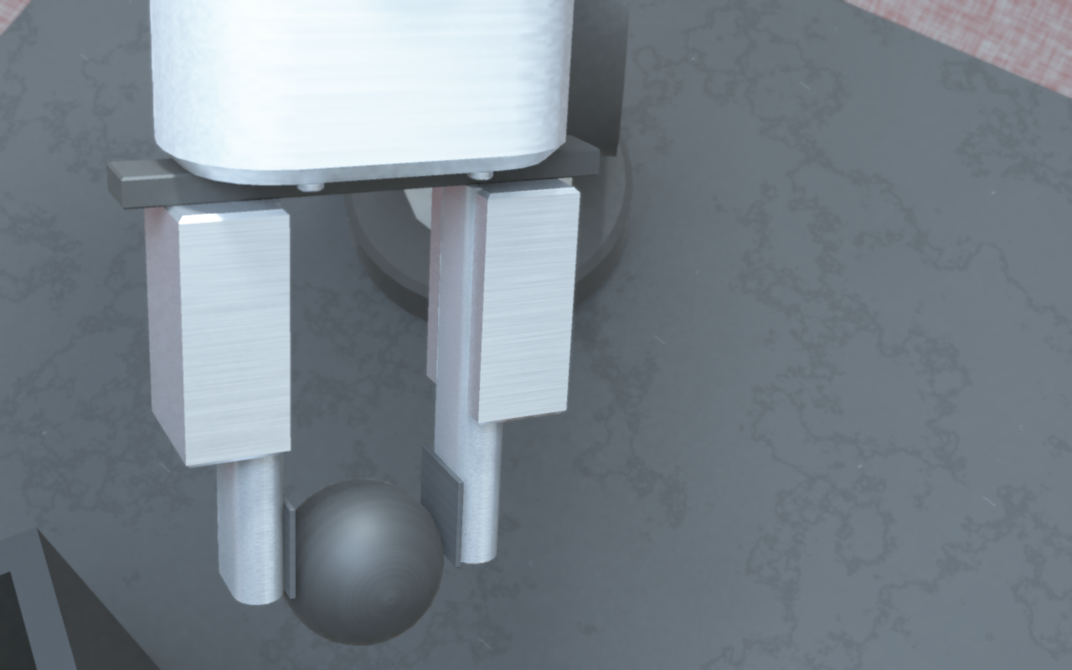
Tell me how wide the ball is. 0.032 meters
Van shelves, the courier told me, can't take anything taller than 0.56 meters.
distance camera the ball 0.312 meters
